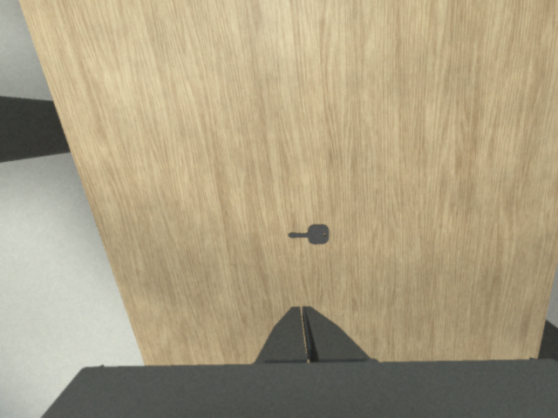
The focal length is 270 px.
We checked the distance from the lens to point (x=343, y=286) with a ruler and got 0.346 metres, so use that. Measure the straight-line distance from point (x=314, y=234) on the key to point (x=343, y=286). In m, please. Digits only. 0.083
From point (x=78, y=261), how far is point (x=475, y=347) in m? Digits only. 1.565
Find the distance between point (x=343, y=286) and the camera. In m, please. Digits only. 0.346
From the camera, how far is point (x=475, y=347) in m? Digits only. 0.372
